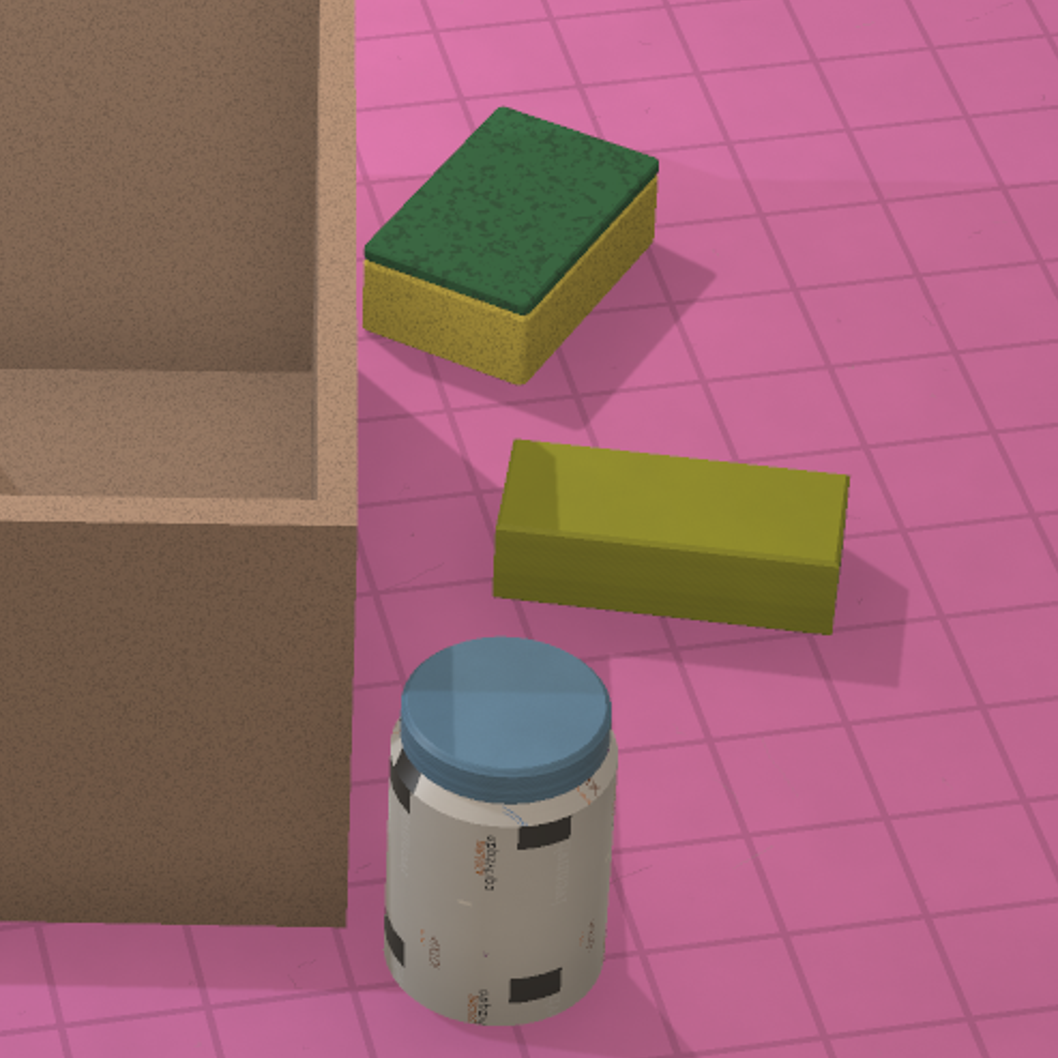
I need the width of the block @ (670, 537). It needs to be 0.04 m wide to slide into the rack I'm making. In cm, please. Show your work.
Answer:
Distance from the camera: about 186.0 cm
Endpoints: (661, 614), (678, 458)
Apparent size = sqrt((678 - 661)^2 + (614 - 458)^2) = 157 px
Focal length: about 5370 px
Actual size = distance from the camera * apparent size / focal length = 186.0 * 157 / 5370 = 5.4 cm
